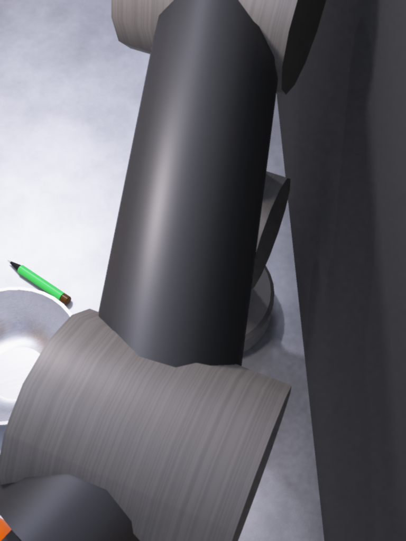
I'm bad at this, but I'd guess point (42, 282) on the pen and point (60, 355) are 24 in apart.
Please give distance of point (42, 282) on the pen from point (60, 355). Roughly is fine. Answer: 18 in
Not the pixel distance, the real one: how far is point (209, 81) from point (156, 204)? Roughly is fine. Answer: 3 in
